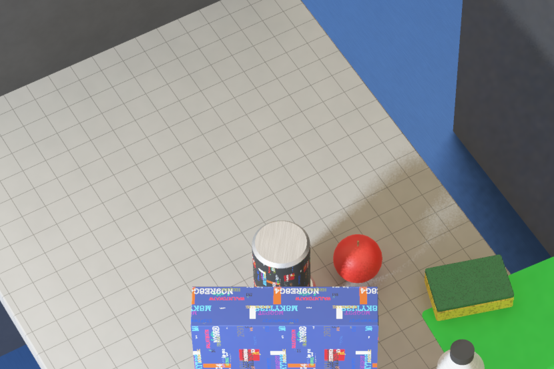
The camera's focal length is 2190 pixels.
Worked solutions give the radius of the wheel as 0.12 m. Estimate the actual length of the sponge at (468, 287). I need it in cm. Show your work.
Depth ~ 288.0 cm
Endpoints: (428, 295), (508, 279)
Span in pixels = sqrt((508 - 428)**2 + (295 - 279)**2) = 82 px
True span = depth * span in pixels / focal length = 288.0 * 82 / 2190 = 10.8 cm
